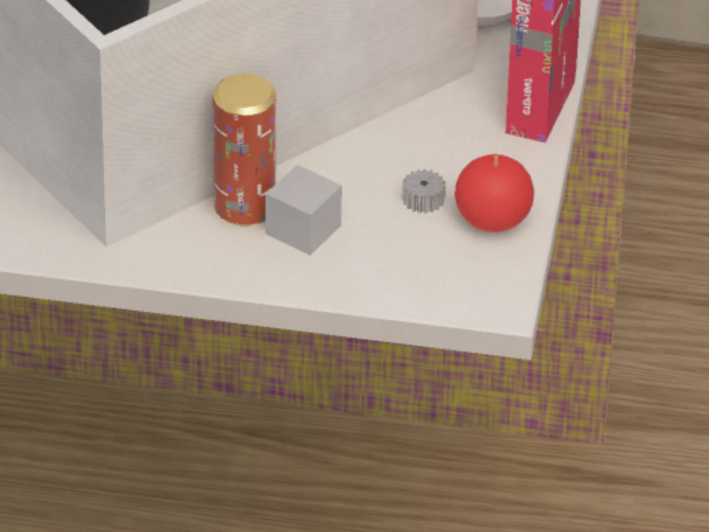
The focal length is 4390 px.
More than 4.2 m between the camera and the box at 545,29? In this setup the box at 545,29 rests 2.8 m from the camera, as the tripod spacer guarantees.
No.

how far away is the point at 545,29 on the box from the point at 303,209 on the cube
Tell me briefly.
It comes to 0.2 m.

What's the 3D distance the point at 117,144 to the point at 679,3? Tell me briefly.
1.3 m

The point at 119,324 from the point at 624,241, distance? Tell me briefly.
0.5 m

